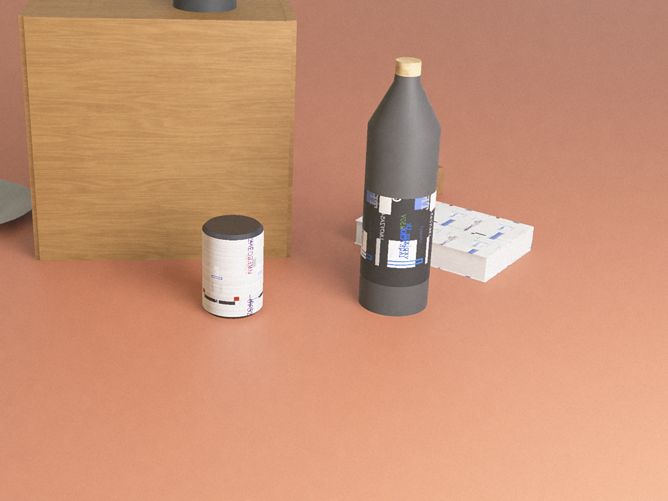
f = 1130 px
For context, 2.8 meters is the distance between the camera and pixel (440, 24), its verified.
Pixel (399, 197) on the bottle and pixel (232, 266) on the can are 0.2 meters apart.
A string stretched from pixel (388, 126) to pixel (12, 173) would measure 0.7 meters.
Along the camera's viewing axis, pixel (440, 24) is 2.8 meters out.
